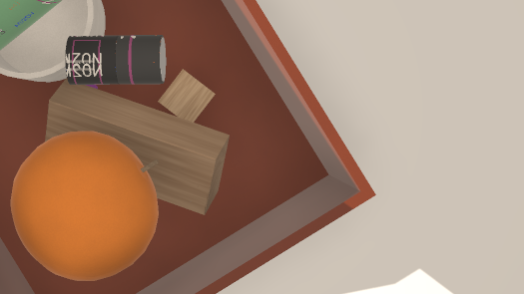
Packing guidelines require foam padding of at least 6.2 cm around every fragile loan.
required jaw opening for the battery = 2.6 cm
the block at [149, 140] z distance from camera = 75.6 cm
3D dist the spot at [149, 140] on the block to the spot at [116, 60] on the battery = 7.3 cm
